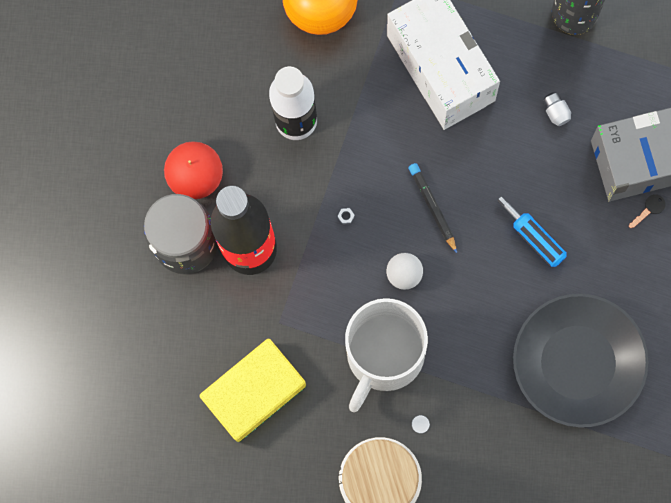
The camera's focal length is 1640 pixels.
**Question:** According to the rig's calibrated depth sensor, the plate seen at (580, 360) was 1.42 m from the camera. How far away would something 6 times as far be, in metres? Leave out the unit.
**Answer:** 8.52

